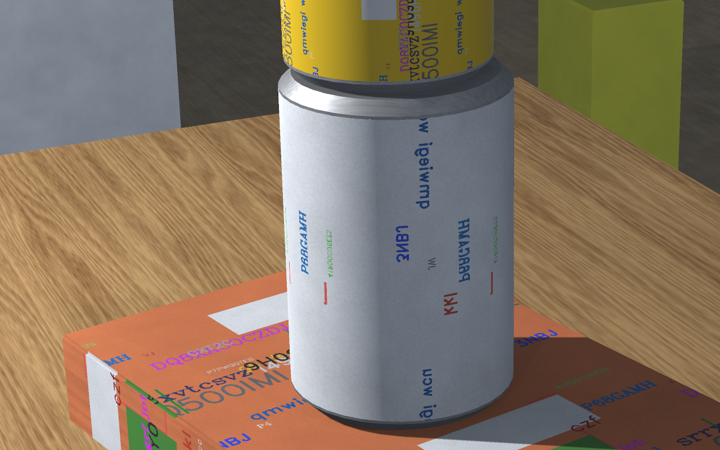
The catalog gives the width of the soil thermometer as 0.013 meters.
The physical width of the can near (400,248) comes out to 0.073 meters.
